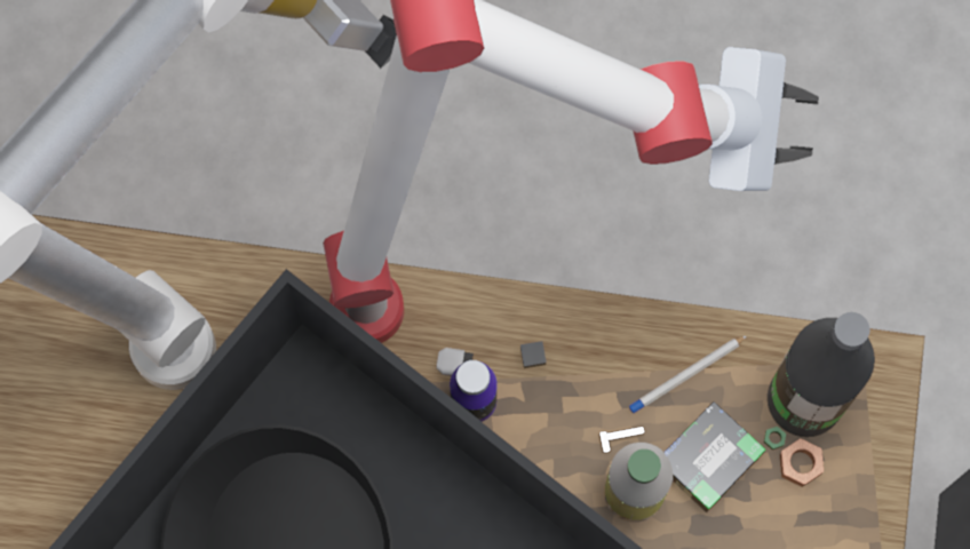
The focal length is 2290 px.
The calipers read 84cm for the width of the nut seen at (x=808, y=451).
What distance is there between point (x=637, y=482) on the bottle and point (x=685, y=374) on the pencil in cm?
About 19cm
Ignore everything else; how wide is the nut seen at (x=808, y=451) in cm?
That 84cm doesn't fit this picture. I'd estimate 5cm.
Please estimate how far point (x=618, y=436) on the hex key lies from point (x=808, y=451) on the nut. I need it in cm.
About 18cm
